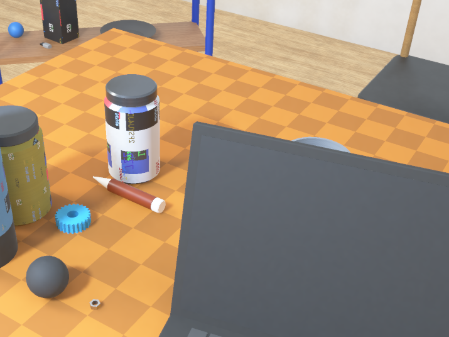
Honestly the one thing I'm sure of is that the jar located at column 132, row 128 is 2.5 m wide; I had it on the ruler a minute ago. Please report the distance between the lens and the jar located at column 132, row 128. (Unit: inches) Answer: 30 inches
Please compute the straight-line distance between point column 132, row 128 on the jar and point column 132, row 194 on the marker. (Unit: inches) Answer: 3.1 inches
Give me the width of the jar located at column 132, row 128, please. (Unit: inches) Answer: Roughly 2.5 inches. The 2.5 m figure must have the wrong number or unit.
